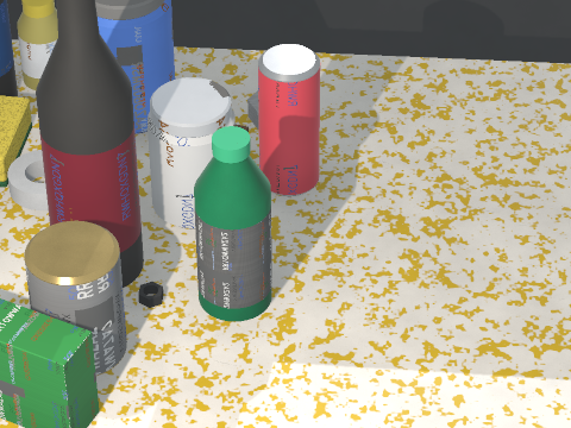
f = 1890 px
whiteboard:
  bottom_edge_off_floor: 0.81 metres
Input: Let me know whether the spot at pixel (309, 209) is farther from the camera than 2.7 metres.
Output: No
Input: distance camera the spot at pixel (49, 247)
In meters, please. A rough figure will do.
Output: 1.5 metres
